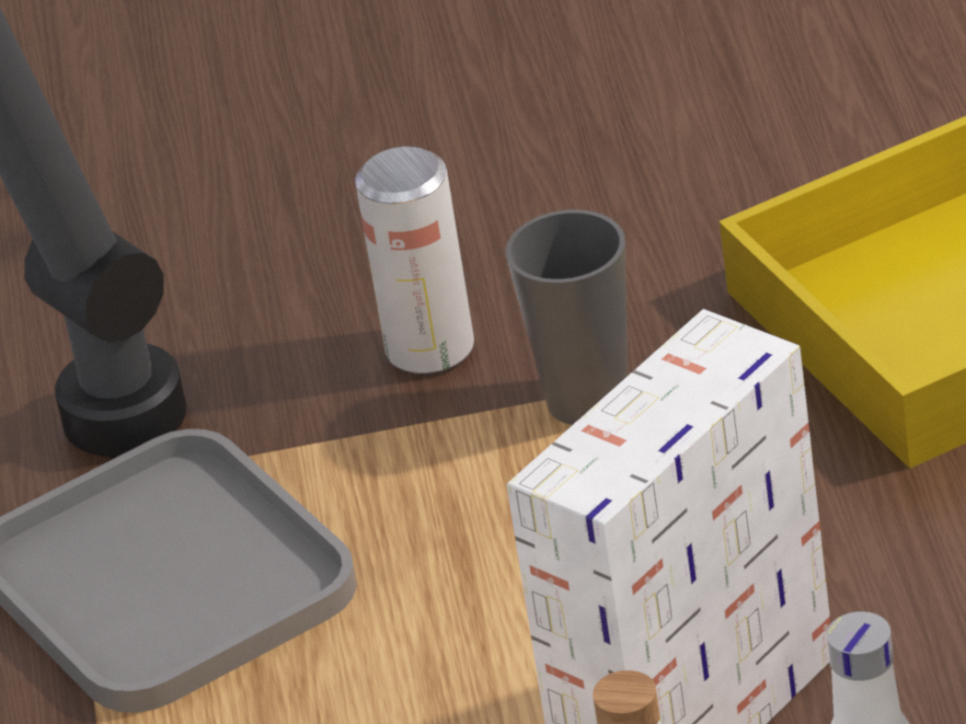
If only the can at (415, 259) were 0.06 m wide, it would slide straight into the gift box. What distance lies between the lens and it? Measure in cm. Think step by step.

Actual size ~ 5.2 cm
Endpoints: (371, 267), (459, 253)
Size in the image = sqrt((459 - 371)**2 + (267 - 253)**2) = 89 px
Focal length ~ 4860 px
Distance = focal length * actual size / size in the image = 4860 * 5.2 / 89 = 284.0 cm
